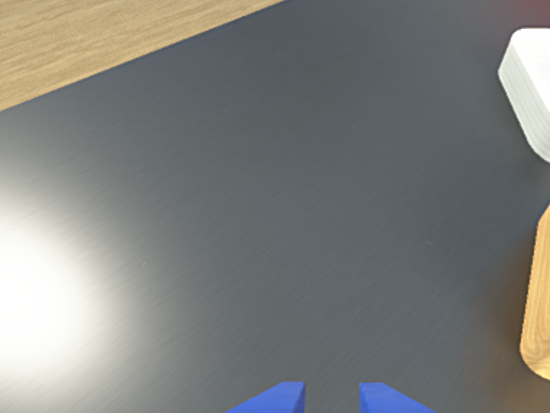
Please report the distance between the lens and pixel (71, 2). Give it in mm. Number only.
2056

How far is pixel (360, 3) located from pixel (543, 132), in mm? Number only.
226

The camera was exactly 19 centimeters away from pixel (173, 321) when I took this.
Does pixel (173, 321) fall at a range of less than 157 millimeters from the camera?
no

